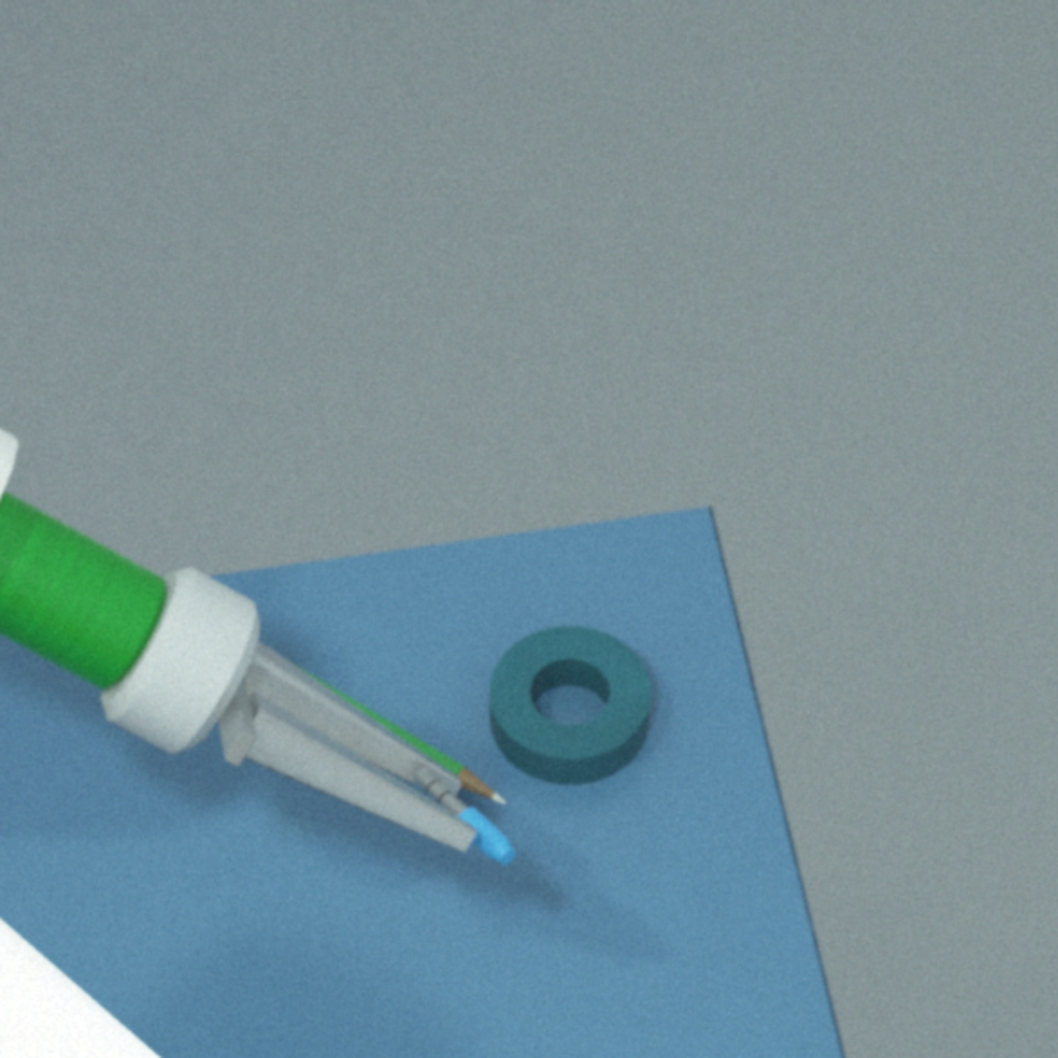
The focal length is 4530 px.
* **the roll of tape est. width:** 0.06 meters
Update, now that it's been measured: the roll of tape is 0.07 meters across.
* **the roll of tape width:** 0.07 meters
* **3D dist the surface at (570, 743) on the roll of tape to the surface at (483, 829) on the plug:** 0.17 meters
